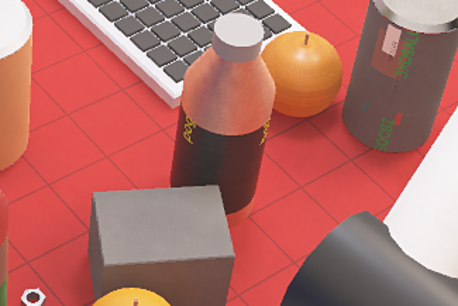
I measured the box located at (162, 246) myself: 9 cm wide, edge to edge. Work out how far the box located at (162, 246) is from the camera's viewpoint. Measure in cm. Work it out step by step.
Real size = 9.0 cm, as given
Endpoints: (89, 257), (233, 249)
Apparent size = sqrt((233 - 89)**2 + (257 - 249)**2) = 144 px
Focal length ~ 1410 px
Depth = focal length * real size / apparent size = 1410 * 9.0 / 144 = 88.1 cm
